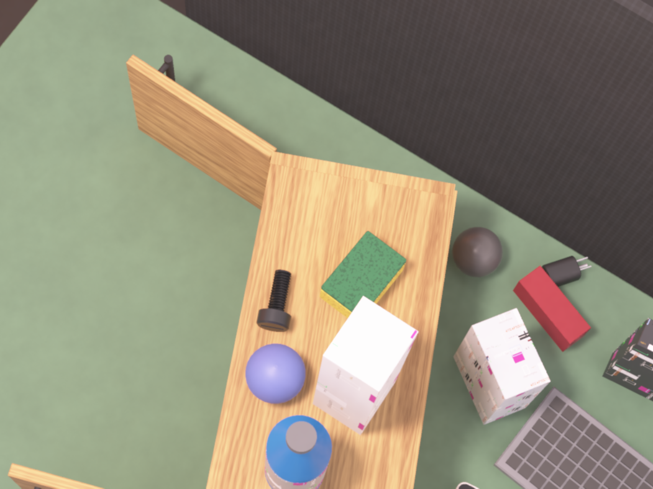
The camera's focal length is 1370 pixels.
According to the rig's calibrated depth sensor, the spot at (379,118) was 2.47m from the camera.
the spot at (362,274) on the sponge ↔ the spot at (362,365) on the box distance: 0.24m
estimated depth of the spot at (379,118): 2.47m
